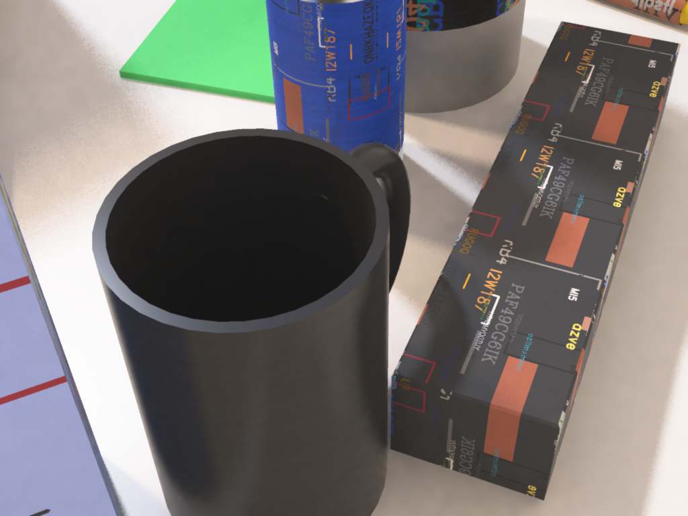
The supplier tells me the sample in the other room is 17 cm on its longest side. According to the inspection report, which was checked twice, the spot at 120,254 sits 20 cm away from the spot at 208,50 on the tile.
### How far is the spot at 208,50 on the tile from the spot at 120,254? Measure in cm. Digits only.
20

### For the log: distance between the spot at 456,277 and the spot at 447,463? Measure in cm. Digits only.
5

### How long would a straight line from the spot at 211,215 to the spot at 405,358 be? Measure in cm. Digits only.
6

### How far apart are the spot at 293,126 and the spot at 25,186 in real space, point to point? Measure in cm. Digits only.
10

